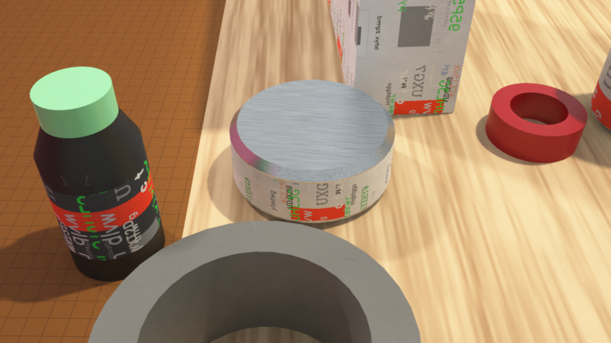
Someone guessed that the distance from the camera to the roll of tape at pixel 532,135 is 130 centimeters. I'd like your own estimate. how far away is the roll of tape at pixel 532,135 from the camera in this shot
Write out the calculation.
True size ≈ 5.0 cm
Opposite edges: (488, 111), (581, 134)
Size in pixels = √((581 - 488)² + (134 - 111)²) = 96 px
Focal length ≈ 600 px
Depth = focal length · true size / size in pixels = 600 · 5.0 / 96 = 31.2 cm
